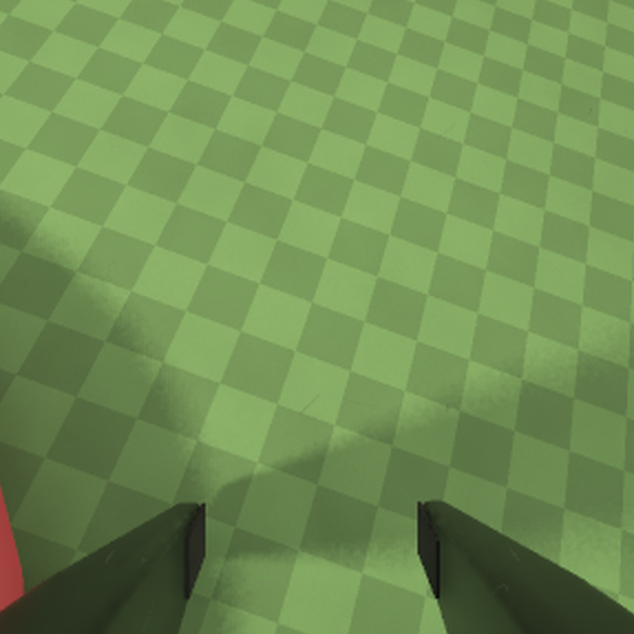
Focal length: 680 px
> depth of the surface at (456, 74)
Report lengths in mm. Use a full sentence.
The camera sees the surface at (456, 74) at a depth of 200 mm.
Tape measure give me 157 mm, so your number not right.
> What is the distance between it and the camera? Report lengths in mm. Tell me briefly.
The depth at the surface at (456, 74) is 157 mm.
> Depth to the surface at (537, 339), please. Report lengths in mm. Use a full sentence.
The distance from the camera to the surface at (537, 339) is 130 mm.
